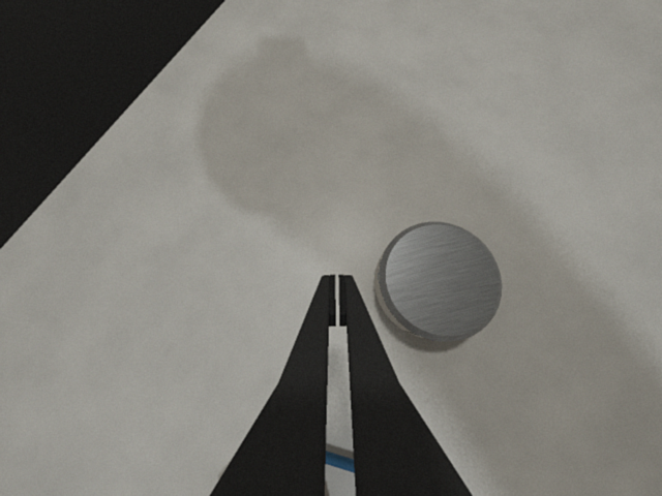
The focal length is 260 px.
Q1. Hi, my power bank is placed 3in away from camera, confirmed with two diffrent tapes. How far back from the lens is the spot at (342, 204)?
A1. Around 9in.

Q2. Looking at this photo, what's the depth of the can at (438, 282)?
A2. Around 7in.

